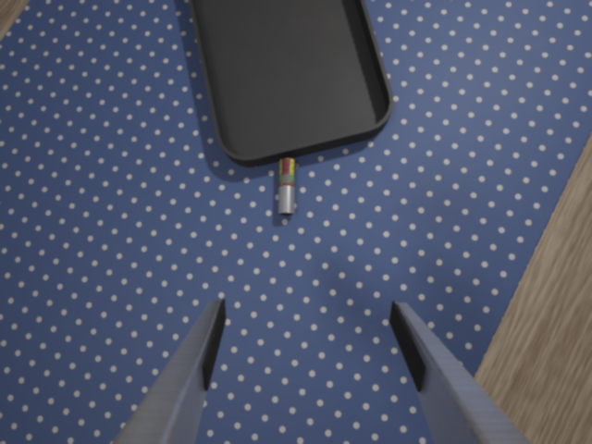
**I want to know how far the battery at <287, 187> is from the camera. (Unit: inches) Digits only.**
12.3

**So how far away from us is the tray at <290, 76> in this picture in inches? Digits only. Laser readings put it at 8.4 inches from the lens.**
8.4

